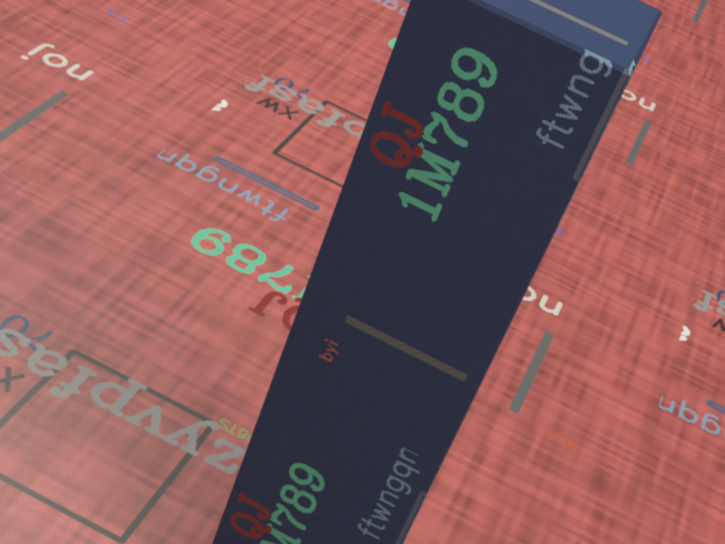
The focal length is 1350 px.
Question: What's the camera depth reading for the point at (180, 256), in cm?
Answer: Approx. 48.5cm.

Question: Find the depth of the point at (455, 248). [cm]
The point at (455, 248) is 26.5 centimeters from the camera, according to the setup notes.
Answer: 26.5cm.

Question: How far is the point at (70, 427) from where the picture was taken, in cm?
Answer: Approx. 37.8cm.

